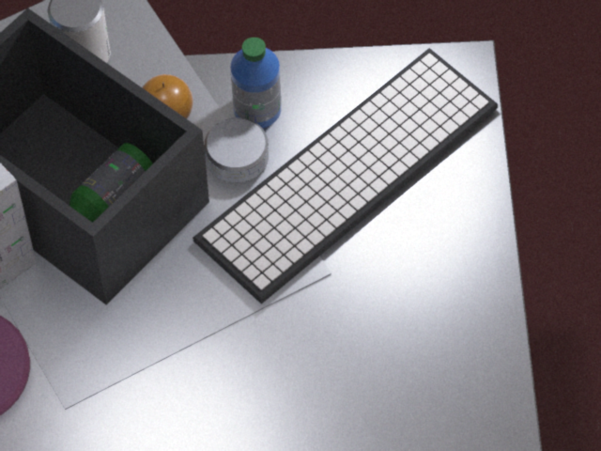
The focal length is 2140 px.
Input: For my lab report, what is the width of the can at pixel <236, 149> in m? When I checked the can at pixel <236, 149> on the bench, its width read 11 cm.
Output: 0.11 meters
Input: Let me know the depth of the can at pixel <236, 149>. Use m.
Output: 3.7 meters
